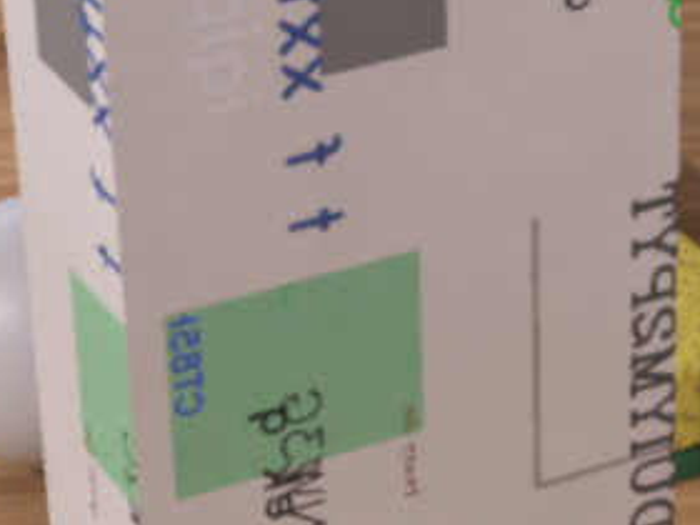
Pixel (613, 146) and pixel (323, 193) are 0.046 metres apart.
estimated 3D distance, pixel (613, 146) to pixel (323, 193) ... 0.046 metres
